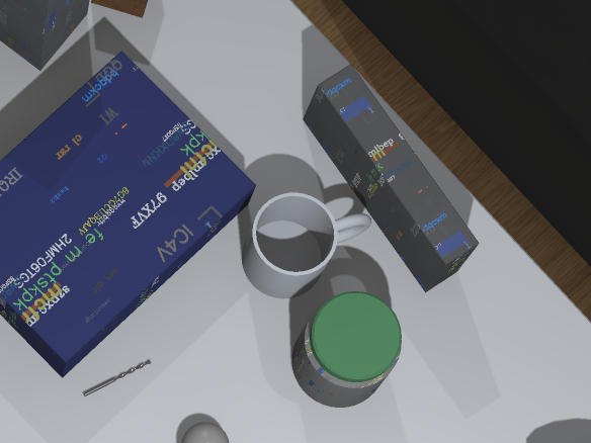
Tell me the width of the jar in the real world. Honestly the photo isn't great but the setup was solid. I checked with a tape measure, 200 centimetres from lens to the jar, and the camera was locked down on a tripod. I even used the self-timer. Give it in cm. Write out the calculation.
Distance ≈ 200.0 cm (your figure)
Edges: (309, 321), (385, 378)
Apparent size = √((385 - 309)² + (378 - 321)²) = 95 px
Focal length ≈ 2580 px
Actual size = distance · apparent size / focal length = 200.0 · 95 / 2580 = 7.4 cm
